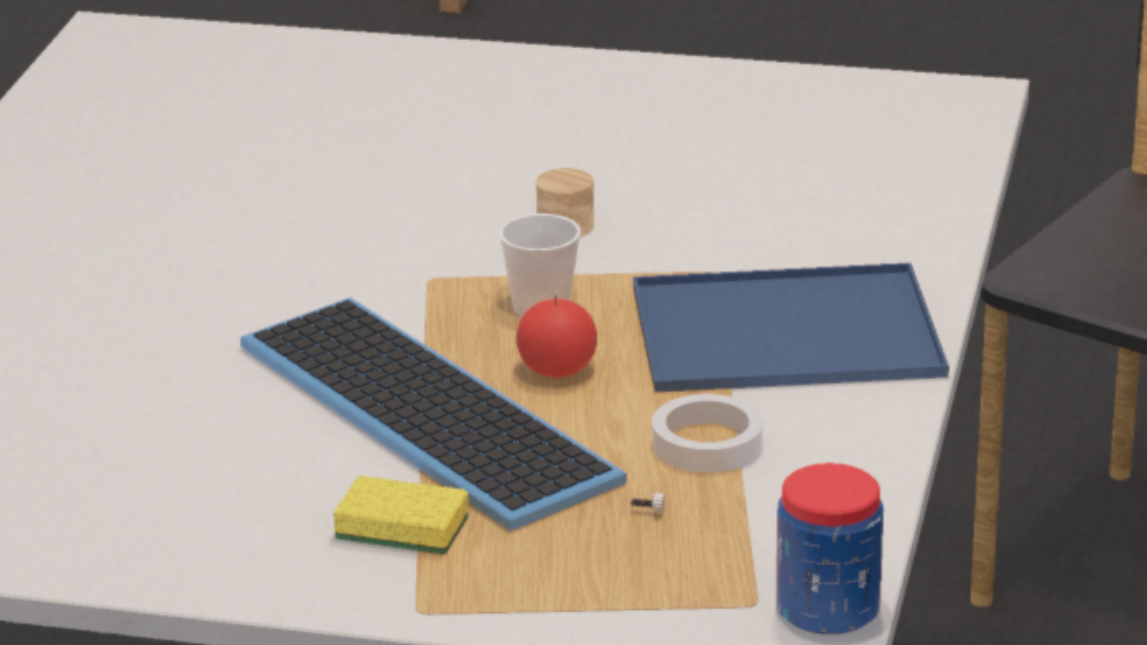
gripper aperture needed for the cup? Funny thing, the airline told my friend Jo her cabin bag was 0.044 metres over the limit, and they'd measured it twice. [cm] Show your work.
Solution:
Depth ≈ 326.2 cm
Edges: (505, 268), (577, 255)
Span in the image = √((577 − 505)² + (268 − 255)²) = 73 px
Focal length ≈ 3380 px
True span = depth × span in the image / focal length = 326.2 × 73 / 3380 = 7.0 cm
